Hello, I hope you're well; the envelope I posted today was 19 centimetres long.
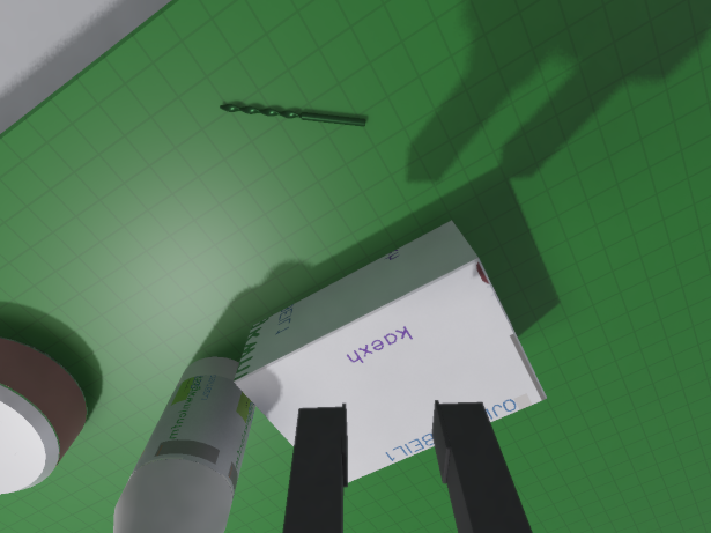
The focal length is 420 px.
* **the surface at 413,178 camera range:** 19 centimetres
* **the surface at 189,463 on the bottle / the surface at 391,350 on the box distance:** 9 centimetres
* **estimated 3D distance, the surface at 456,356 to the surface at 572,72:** 13 centimetres
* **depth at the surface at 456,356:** 18 centimetres
